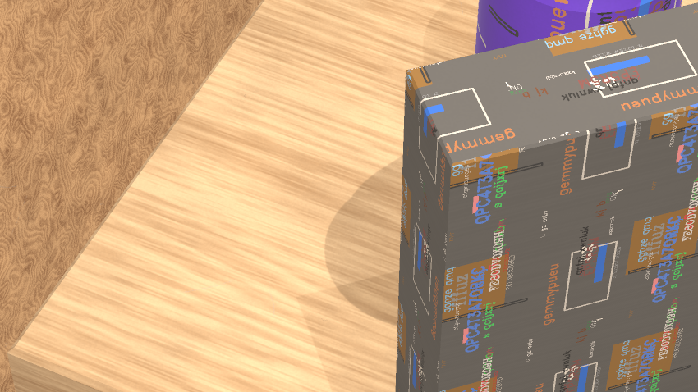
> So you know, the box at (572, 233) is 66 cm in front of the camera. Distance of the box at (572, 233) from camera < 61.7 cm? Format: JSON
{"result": false}
